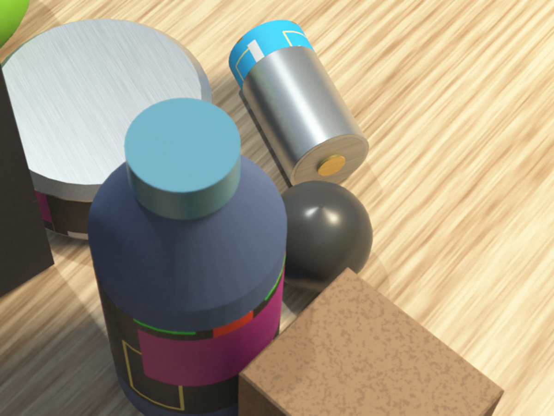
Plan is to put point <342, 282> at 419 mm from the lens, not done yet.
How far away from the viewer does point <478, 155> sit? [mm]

444

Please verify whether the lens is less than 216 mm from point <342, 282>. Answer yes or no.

no

